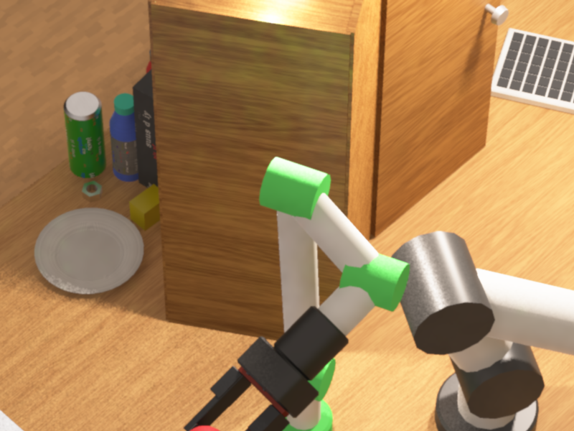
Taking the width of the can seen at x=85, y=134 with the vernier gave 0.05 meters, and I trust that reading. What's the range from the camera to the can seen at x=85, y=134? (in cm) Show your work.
Actual size = 5.0 cm (given)
Edges: (66, 136), (103, 133)
Size in pixels = sqrt((103 - 66)^2 + (136 - 133)^2) = 37 px
Focal length ≈ 2480 px
Depth = focal length * actual size / size in pixels = 2480 * 5.0 / 37 = 335.1 cm
